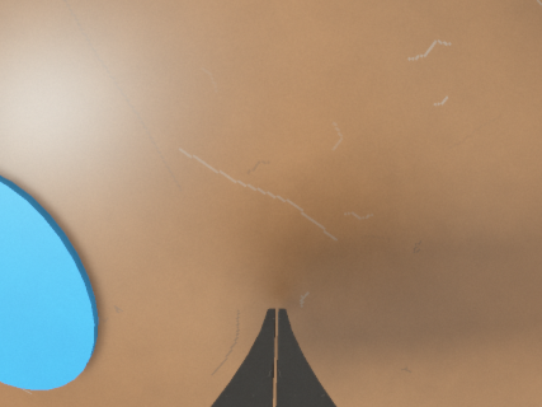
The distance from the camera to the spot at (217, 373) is 15.7 centimetres.
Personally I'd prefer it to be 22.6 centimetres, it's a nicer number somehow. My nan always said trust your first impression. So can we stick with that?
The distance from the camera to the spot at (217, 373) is 15.7 centimetres.
